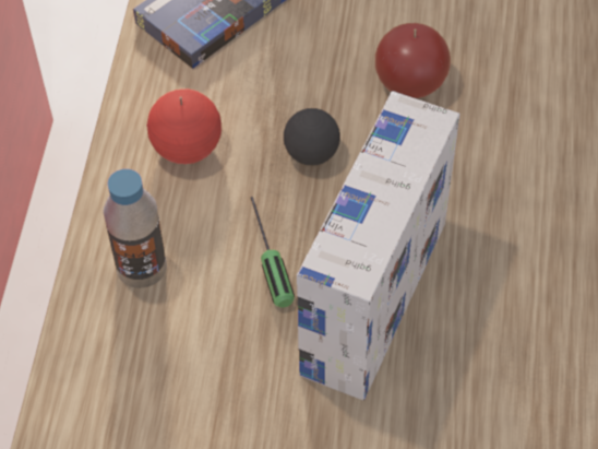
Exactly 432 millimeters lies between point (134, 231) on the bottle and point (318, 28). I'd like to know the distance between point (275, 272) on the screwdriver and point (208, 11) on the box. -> Approximately 384 millimeters
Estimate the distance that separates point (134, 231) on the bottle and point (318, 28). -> 432 millimeters
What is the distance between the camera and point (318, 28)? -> Approximately 1700 millimeters
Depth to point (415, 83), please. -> Approximately 1583 millimeters
